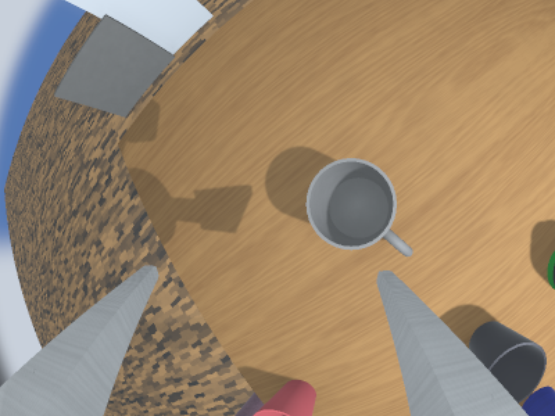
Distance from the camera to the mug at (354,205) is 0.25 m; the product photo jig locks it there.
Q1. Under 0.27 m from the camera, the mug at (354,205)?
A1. Yes.

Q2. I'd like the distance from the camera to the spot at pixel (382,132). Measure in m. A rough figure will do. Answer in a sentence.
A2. The range from the camera to the spot at pixel (382,132) is 0.24 m.

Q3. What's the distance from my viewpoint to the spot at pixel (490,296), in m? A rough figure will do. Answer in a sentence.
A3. The spot at pixel (490,296) has a depth from the camera of 0.2 m.

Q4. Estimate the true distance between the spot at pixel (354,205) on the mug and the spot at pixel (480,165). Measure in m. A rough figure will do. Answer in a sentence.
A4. Taking depth into account, the spot at pixel (354,205) on the mug and the spot at pixel (480,165) are 0.14 m apart.

